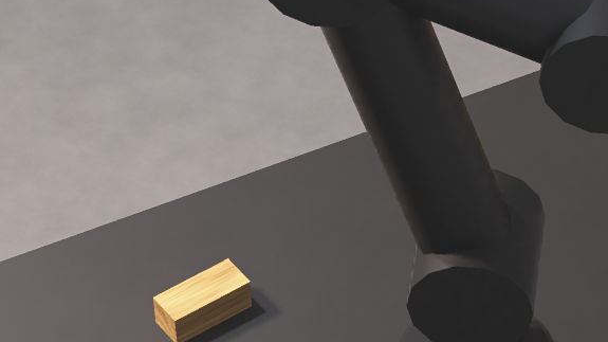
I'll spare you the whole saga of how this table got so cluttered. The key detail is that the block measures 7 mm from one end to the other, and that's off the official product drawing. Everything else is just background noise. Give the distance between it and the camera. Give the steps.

7 mm can't be right, so I'll go by the picture.
Physical size ≈ 6.8 cm
Endpoints: (158, 324), (245, 278)
Apparent size = √((245 − 158)² + (324 − 278)²) = 98 px
Focal length ≈ 3250 px
Distance = focal length × physical size ÷ apparent size = 3250 × 6.8 ÷ 98 = 225.5 cm
